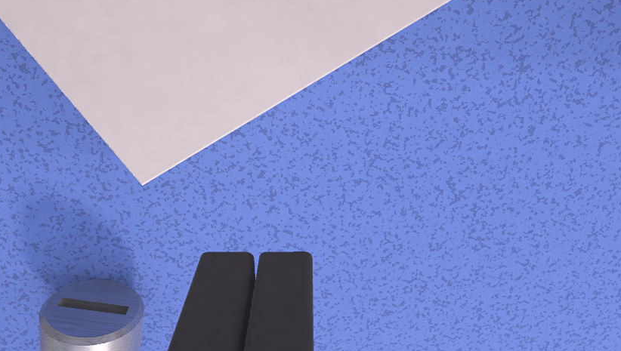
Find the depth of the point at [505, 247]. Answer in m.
~0.21 m

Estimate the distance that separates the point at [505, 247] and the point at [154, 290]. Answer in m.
~0.157 m

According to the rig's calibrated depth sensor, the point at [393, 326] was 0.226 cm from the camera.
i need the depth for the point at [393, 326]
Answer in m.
It looks closer to 0.226 m, so I'd double-check that 0.226 cm.

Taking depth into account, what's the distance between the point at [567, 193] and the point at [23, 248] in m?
~0.229 m

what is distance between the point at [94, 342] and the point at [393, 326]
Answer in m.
~0.13 m

